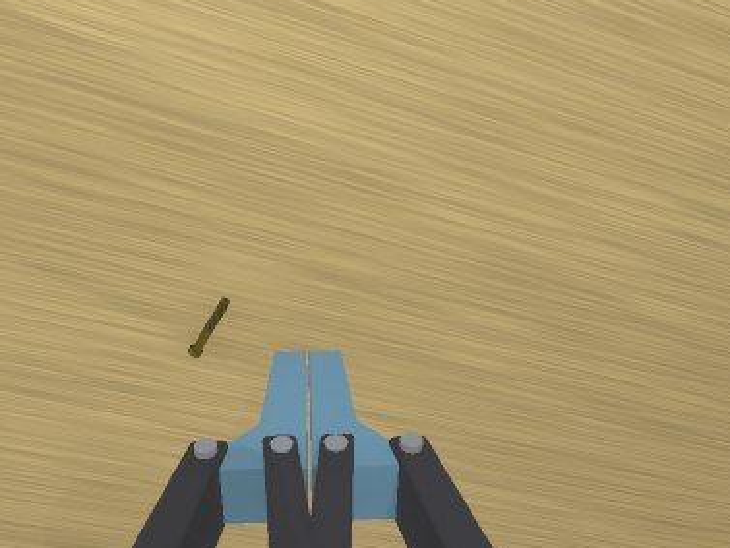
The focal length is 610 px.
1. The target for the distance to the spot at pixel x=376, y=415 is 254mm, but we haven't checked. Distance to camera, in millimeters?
207mm
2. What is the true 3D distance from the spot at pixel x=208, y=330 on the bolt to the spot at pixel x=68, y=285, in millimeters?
42mm
